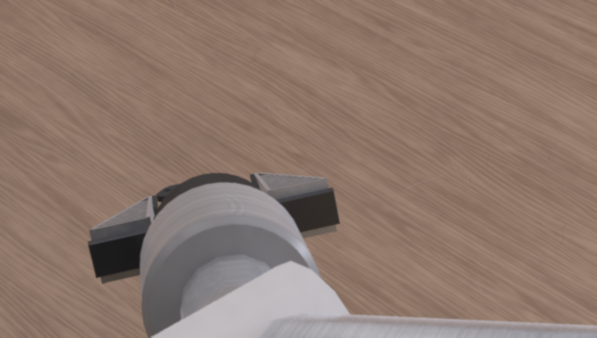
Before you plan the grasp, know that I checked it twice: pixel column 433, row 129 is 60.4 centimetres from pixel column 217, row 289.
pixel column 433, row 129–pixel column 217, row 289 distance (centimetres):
60.4
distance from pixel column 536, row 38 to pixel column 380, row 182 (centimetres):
22.3
